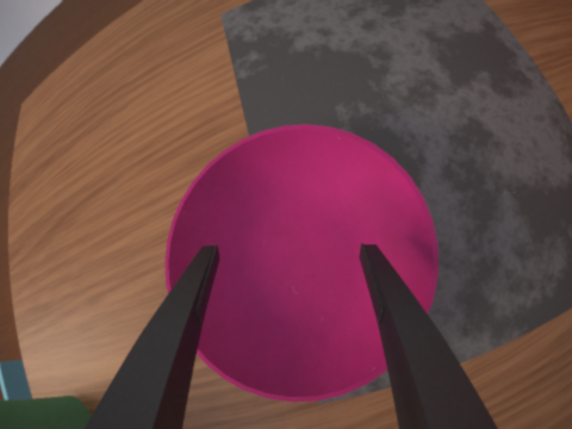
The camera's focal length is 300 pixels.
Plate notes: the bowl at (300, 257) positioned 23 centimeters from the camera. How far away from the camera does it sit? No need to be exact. 23 centimeters
